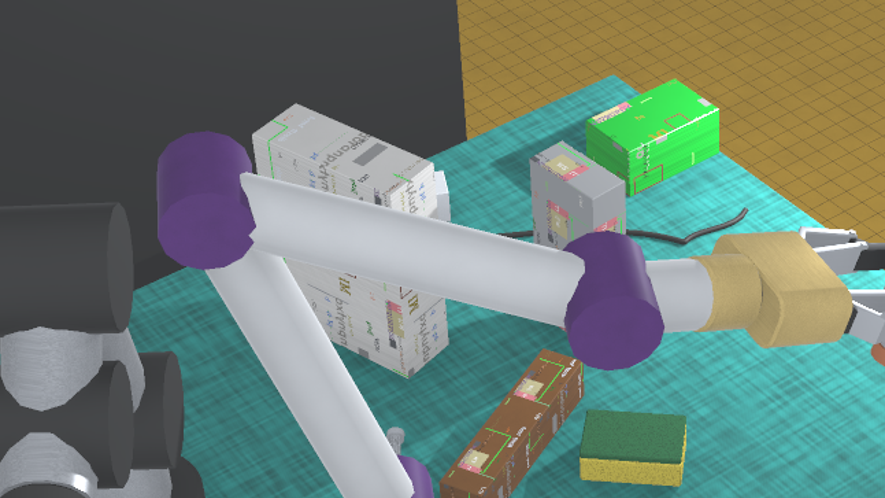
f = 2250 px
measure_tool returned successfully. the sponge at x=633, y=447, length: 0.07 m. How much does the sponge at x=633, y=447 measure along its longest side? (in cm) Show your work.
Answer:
True size ≈ 7.0 cm (from the question)
No estimate is needed, so the answer is 7.0 cm.
